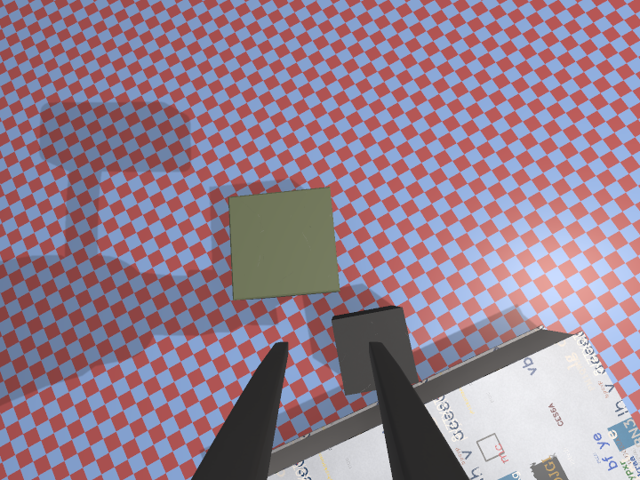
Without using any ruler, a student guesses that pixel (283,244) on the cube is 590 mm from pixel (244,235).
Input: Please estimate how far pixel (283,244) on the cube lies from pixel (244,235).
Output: 20 mm
